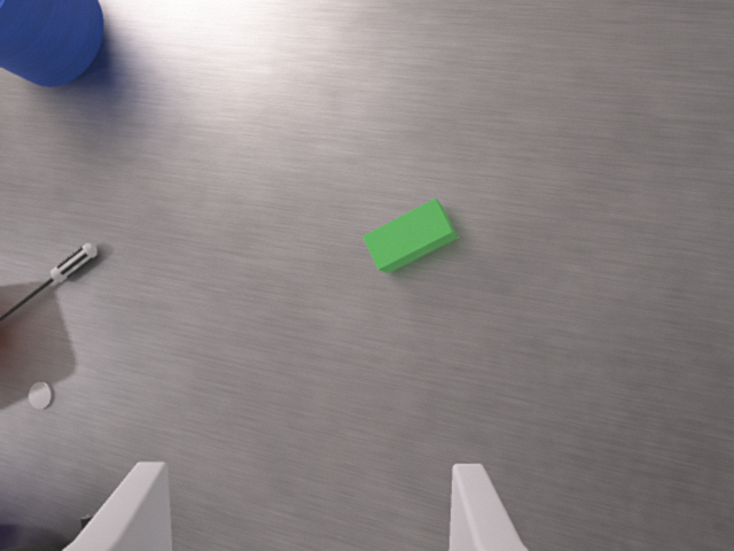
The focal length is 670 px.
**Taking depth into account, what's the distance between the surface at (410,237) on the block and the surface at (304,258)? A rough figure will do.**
Approx. 3 inches.

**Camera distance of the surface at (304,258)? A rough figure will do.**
Approx. 18 inches.

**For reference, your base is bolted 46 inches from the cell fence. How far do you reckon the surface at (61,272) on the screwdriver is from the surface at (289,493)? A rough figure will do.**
Approx. 9 inches.

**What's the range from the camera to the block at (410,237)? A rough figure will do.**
Approx. 16 inches.

